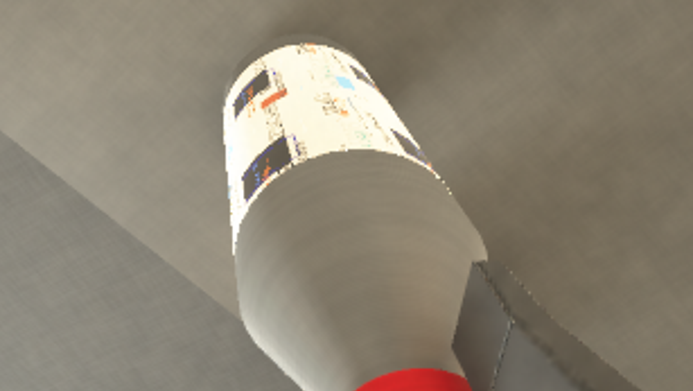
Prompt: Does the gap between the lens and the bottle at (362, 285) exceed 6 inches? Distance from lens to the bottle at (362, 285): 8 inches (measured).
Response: yes

